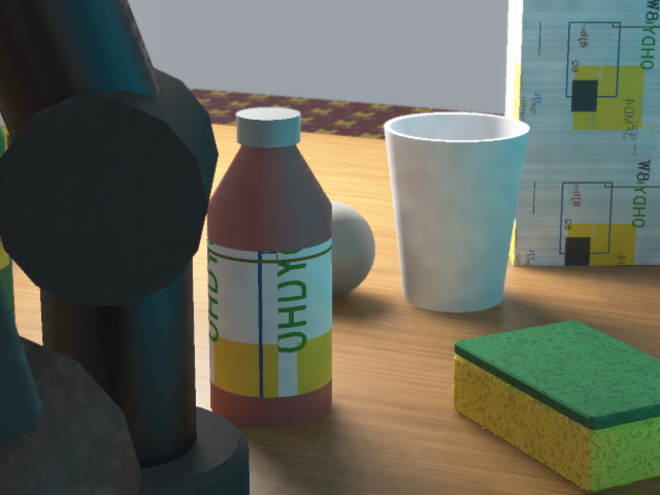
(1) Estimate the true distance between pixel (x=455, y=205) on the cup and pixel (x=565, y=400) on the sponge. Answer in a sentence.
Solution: The segment joining pixel (x=455, y=205) on the cup and pixel (x=565, y=400) on the sponge has a length of 22.7 centimeters.
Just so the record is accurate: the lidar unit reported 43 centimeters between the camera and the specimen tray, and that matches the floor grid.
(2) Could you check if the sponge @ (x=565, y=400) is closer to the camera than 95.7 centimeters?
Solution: yes
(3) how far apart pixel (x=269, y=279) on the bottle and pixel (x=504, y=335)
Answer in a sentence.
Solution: The 3D distance between pixel (x=269, y=279) on the bottle and pixel (x=504, y=335) comes to 12.2 centimeters.
